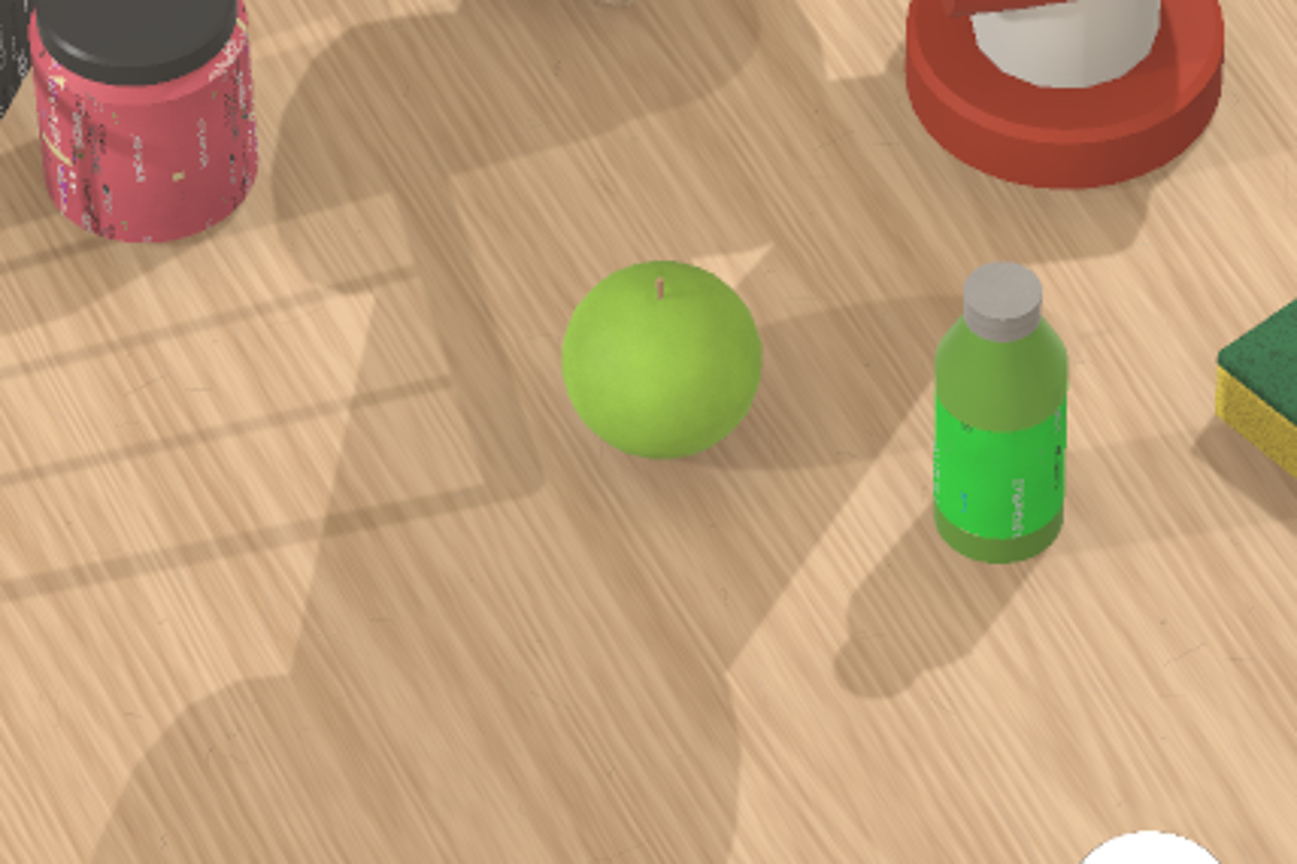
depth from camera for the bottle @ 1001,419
roughly 3.1 m
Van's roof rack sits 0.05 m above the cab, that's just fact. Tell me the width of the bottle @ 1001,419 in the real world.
roughly 0.05 m
